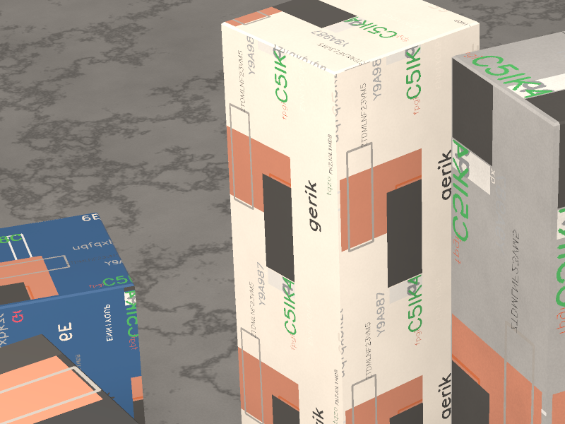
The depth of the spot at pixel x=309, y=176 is 80.3 centimetres.
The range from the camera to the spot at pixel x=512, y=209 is 75.3 centimetres.
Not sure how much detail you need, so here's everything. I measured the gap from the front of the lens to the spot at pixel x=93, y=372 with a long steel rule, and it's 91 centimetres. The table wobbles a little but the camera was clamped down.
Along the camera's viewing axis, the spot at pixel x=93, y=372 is 91 centimetres out.
